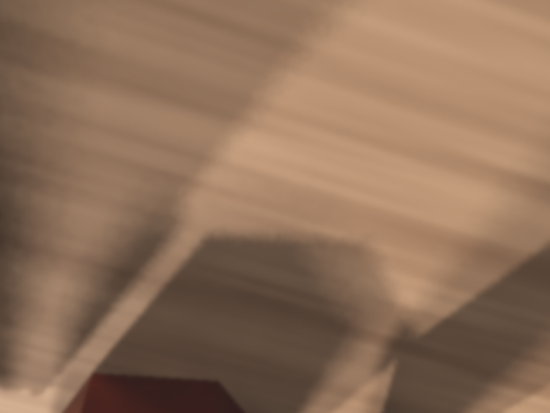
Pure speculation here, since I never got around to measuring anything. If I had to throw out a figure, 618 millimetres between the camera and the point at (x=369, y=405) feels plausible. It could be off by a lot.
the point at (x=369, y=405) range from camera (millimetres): 113
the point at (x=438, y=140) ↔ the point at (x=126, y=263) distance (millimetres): 48
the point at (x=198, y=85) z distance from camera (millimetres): 77
